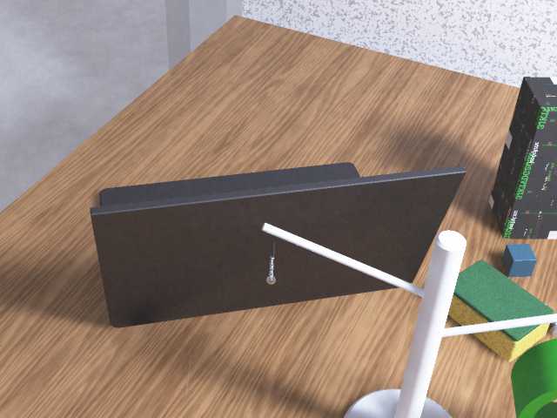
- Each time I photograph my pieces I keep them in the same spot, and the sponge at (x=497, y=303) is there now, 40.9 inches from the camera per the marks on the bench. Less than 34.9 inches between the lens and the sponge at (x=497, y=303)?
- No.
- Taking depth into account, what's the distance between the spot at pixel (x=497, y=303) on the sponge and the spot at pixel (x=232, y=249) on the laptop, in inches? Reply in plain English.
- In the real scene, the spot at pixel (x=497, y=303) on the sponge and the spot at pixel (x=232, y=249) on the laptop are separated by 14.7 inches, point to point.
